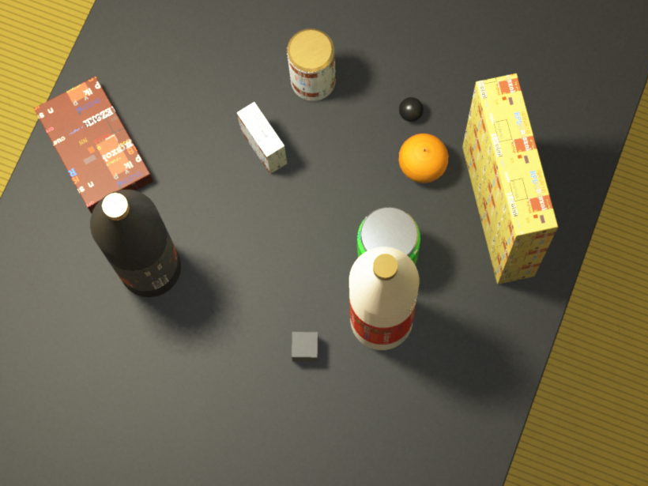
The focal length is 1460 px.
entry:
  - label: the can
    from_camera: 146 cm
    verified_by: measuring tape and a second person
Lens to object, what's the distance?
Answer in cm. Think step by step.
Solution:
Distance from the camera = 146.0 cm (your figure)
No estimate is needed, so the answer is 146.0 cm.
